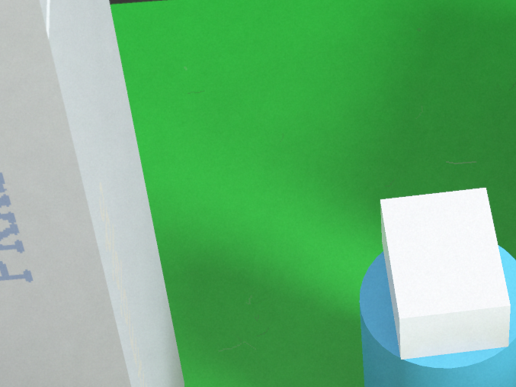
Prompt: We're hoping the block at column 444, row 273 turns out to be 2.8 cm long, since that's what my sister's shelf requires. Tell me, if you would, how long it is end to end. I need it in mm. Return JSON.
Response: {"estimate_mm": 29}

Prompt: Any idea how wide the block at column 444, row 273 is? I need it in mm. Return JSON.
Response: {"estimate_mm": 20}

